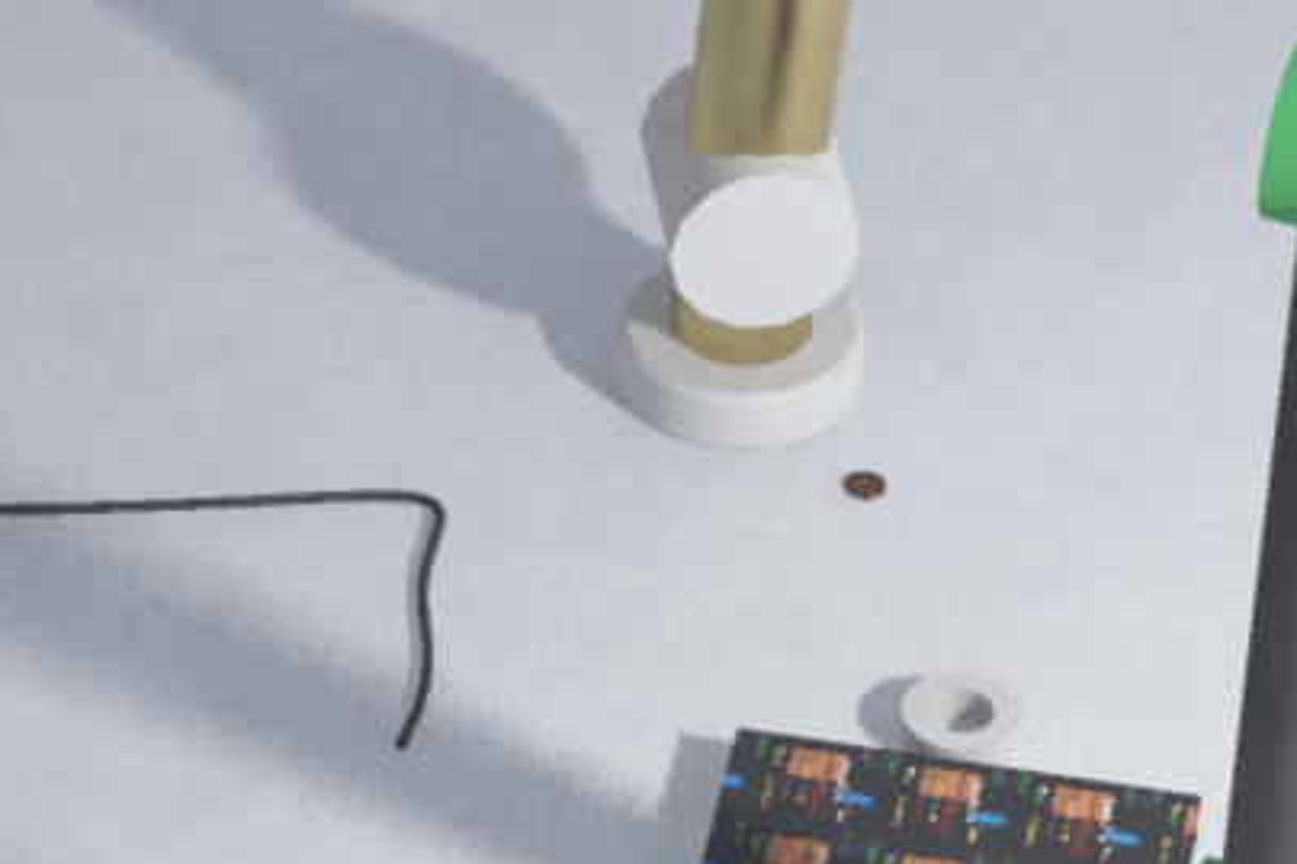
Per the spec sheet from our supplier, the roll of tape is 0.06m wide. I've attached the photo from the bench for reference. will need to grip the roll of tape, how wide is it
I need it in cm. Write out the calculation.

Real span ≈ 6.0 cm (from the question)
So the width is 6.0 cm.
